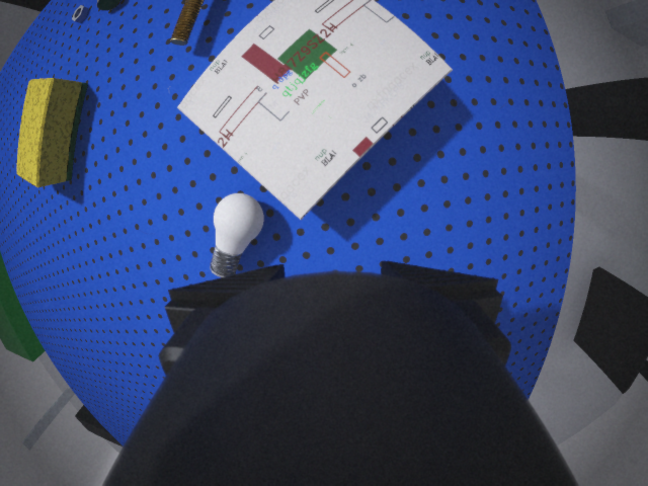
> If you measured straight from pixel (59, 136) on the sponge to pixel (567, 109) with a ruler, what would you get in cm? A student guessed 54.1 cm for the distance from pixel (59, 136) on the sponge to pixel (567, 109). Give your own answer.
About 39 cm.
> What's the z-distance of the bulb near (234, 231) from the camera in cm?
The bulb near (234, 231) sits about 12.6 cm away.
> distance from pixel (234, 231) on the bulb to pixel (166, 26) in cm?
Around 15.7 cm.
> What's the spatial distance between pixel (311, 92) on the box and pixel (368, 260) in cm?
Roughly 10.1 cm.
